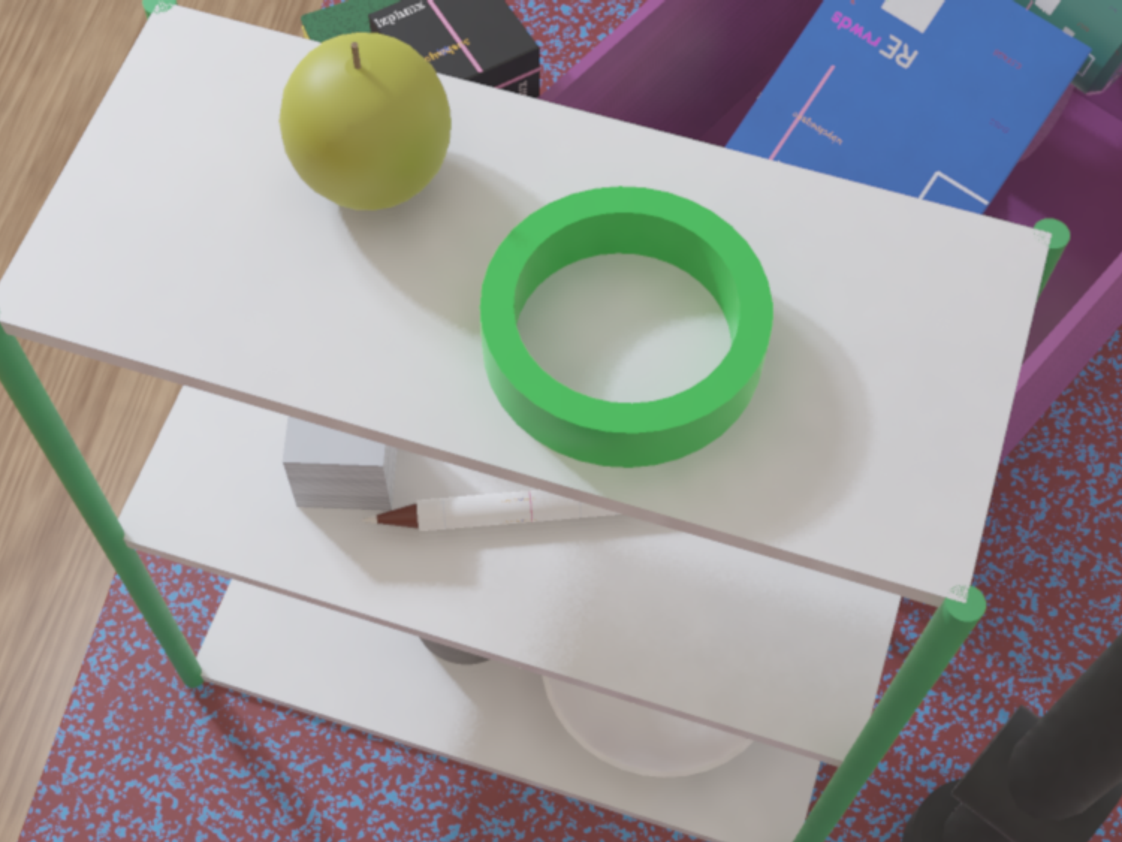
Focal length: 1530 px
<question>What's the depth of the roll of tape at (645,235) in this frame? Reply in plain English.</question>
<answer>The roll of tape at (645,235) is at a depth of 54 centimeters.</answer>
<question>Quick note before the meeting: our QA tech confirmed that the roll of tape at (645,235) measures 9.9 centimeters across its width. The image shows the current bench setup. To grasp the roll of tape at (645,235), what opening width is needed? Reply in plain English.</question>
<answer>The true width of the roll of tape at (645,235) is 9.9 centimeters.</answer>
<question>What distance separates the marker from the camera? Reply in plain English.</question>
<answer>The depth of the marker is 71.1 centimeters.</answer>
